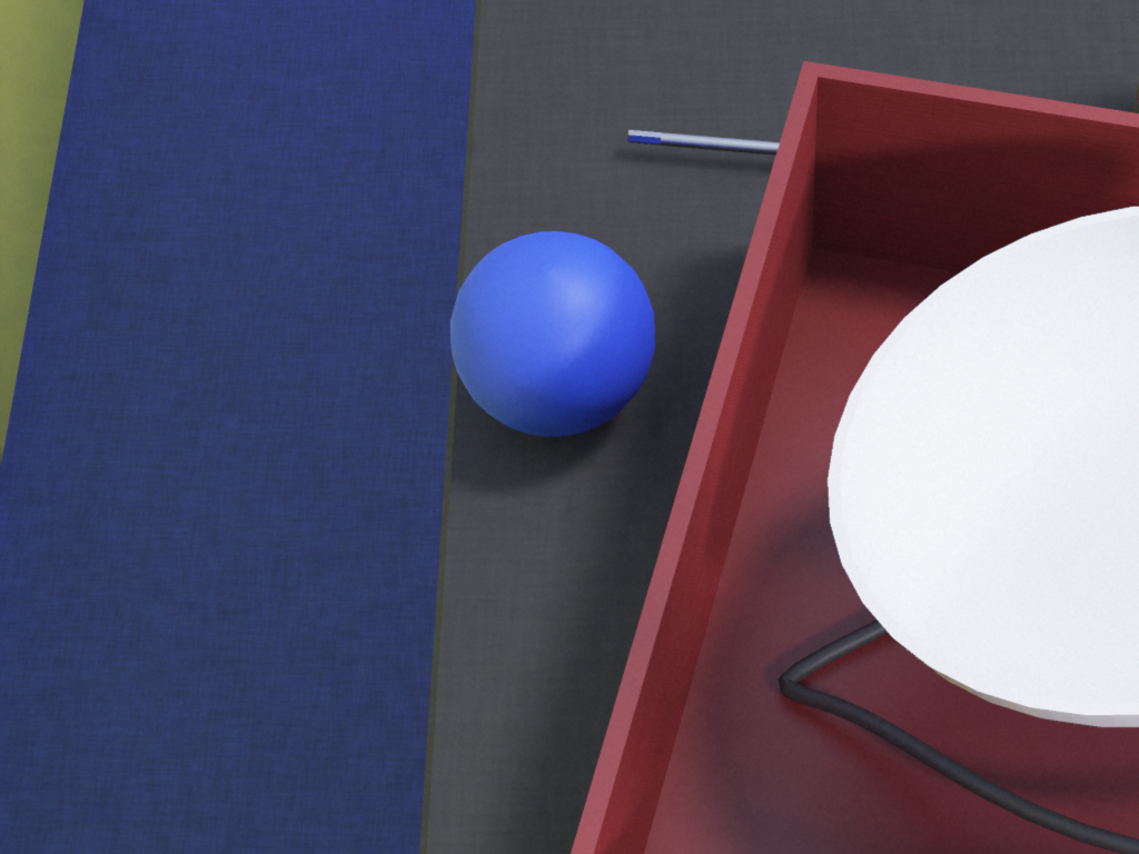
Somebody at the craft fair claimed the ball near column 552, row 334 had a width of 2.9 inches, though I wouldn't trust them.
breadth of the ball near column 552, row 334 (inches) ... 2.2
